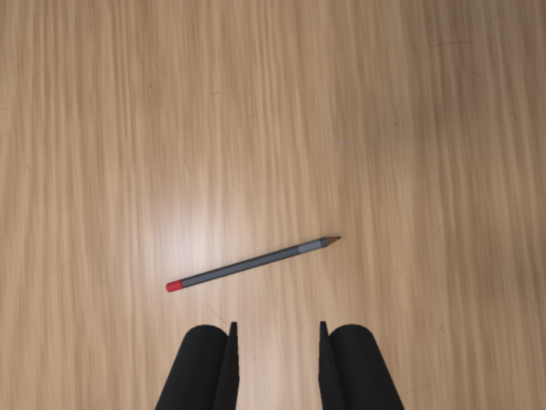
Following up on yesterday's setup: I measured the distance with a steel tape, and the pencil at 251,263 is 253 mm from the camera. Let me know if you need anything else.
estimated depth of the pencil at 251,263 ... 253 mm
